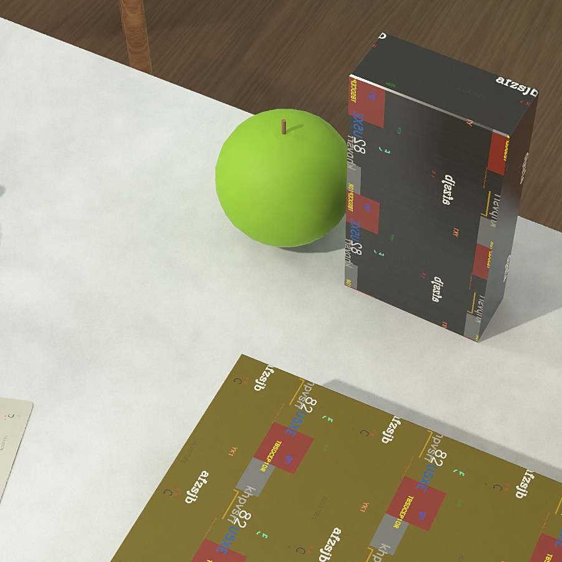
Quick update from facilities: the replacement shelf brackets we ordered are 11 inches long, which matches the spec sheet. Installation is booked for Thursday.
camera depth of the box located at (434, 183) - 27.7 inches.
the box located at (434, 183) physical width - 3.6 inches.
